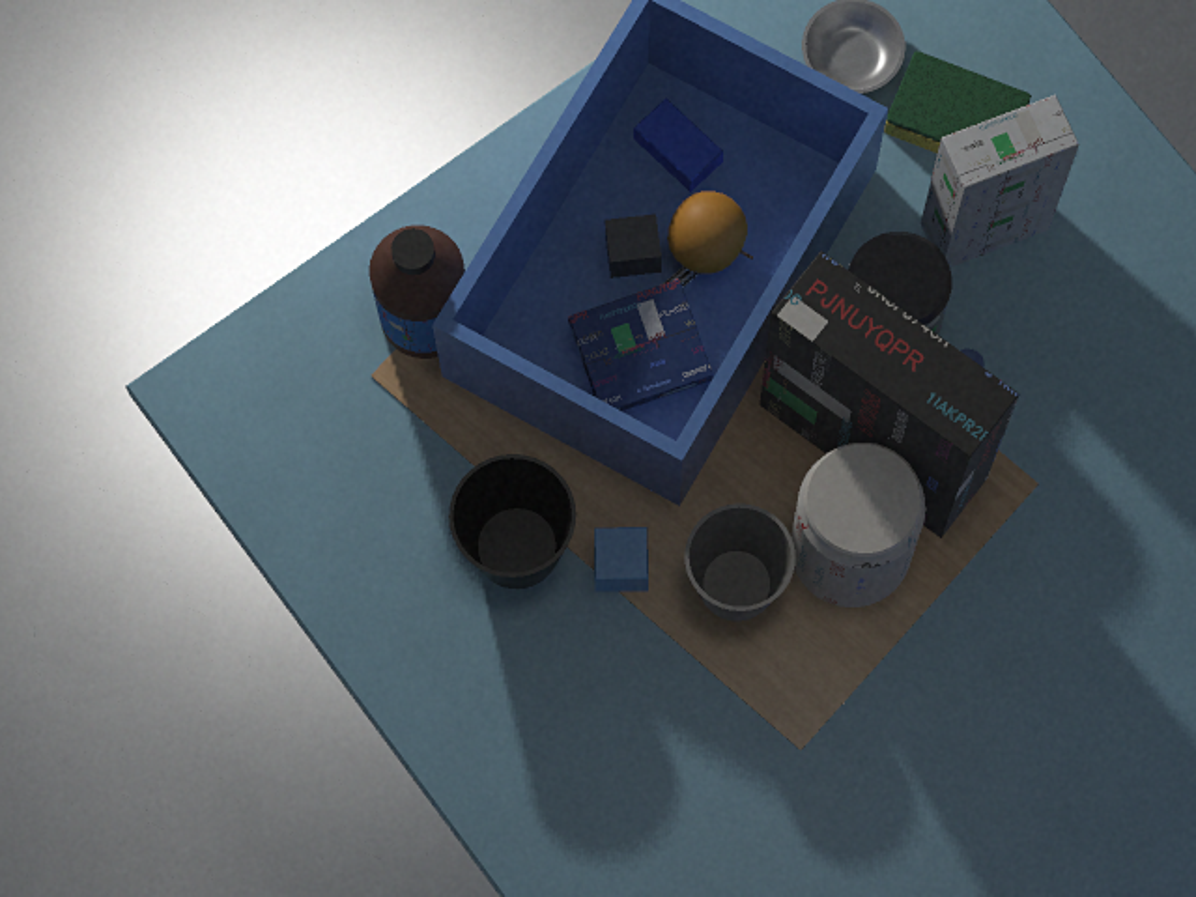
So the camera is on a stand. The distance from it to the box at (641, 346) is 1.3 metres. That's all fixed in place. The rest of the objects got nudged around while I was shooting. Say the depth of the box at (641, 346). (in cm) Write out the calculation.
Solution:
Depth ≈ 130.0 cm (given)
Answer: 130.0 cm
